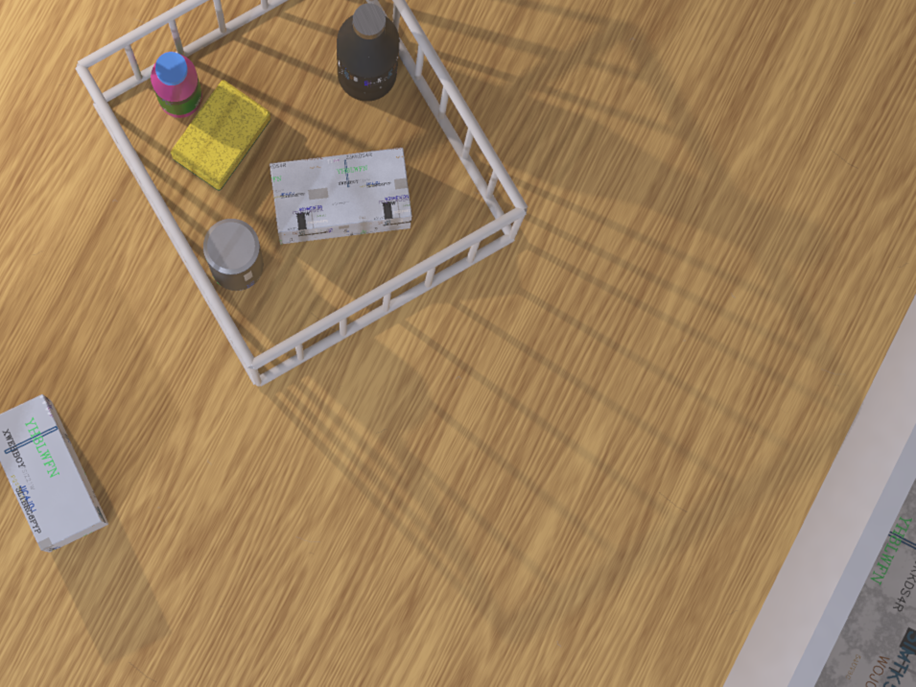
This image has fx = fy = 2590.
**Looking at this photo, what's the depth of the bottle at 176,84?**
Around 248 cm.

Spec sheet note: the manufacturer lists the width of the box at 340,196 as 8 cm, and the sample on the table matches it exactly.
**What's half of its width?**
4 cm.

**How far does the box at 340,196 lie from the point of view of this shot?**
Around 249 cm.

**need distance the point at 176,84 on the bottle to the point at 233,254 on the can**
Around 17 cm.

